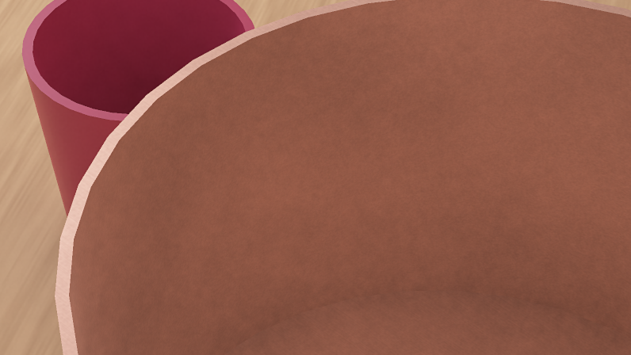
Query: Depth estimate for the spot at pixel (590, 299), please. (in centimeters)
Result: Around 48.3 cm
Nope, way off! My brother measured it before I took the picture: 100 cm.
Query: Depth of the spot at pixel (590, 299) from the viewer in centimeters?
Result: 100 cm
